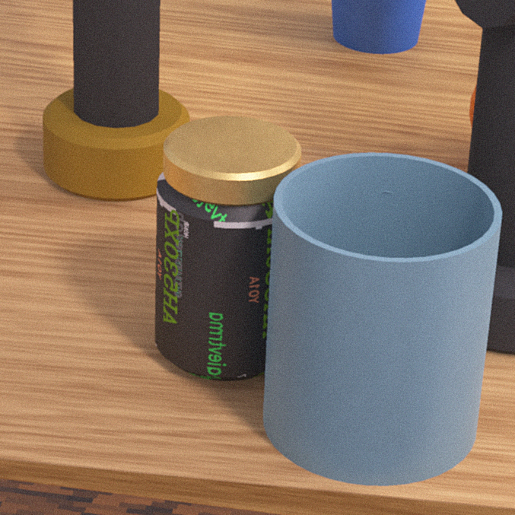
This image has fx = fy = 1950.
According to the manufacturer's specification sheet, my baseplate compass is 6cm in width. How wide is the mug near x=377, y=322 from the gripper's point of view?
8.7cm
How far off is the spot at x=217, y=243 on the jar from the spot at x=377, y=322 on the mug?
9.1cm
